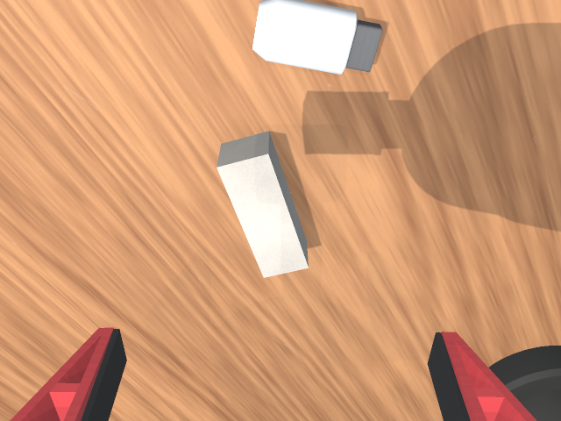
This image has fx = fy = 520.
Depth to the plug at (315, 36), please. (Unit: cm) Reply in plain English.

The distance from the camera to the plug at (315, 36) is 19.8 cm.

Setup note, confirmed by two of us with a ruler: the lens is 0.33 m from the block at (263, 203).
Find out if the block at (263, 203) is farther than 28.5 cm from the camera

yes

